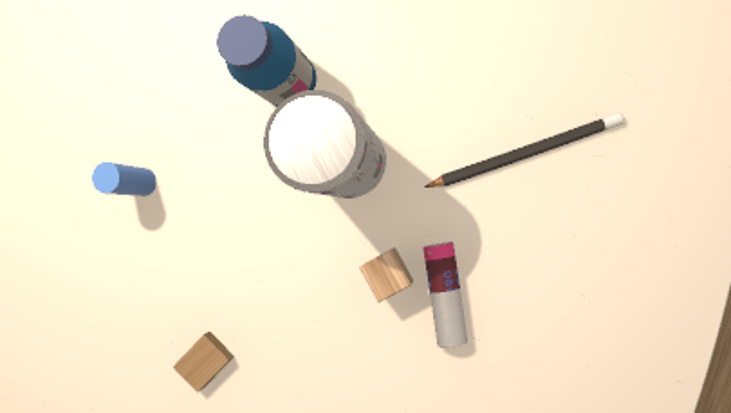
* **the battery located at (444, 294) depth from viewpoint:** 42.8 centimetres
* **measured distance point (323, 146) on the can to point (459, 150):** 15.2 centimetres
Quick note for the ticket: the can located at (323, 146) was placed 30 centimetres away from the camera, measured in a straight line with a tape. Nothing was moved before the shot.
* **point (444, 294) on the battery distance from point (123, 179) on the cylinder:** 21.4 centimetres
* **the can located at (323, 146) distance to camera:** 30 centimetres
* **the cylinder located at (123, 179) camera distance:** 39 centimetres
